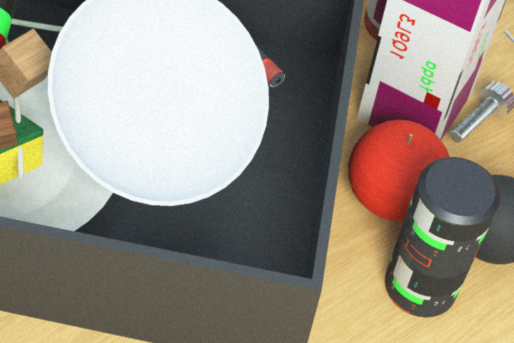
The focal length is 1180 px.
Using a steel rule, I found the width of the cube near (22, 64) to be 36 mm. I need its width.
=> 36 mm
